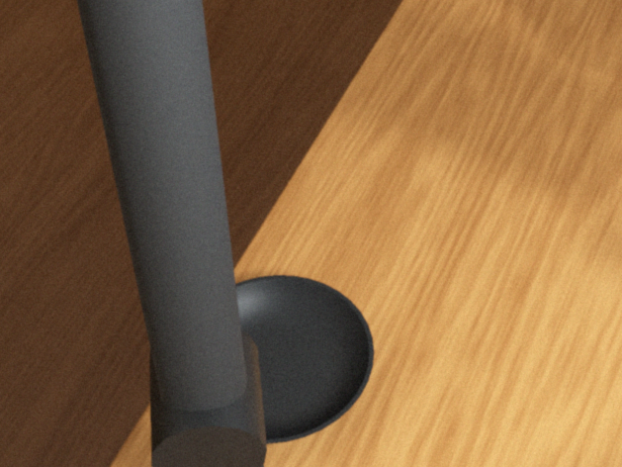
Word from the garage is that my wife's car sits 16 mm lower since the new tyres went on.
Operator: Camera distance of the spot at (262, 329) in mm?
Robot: 824 mm
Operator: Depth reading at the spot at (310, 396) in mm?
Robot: 787 mm
